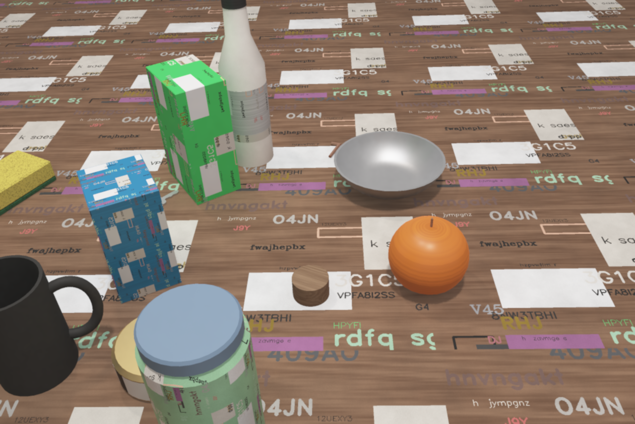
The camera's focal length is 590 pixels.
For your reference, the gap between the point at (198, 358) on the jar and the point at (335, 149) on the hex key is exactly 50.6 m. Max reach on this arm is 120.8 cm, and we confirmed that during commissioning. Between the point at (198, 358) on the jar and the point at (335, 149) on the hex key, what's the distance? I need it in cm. That 50.6 m doesn't fit this picture. I'd estimate 50.6 cm.
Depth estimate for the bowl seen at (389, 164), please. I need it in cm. 79.9 cm.
